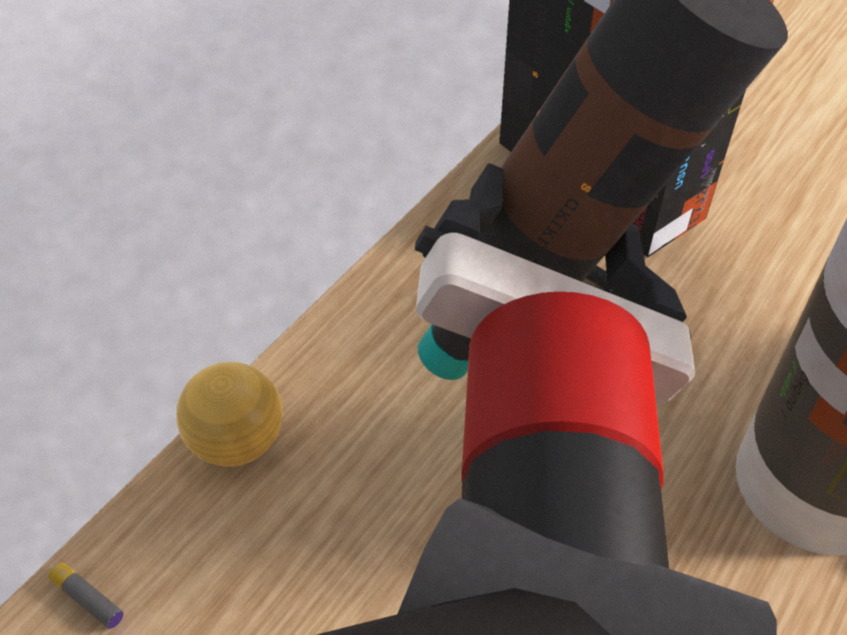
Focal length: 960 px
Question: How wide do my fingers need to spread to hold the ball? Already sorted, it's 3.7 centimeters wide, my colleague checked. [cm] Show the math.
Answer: True span ≈ 3.7 cm, as given
So the width is 3.7 cm.
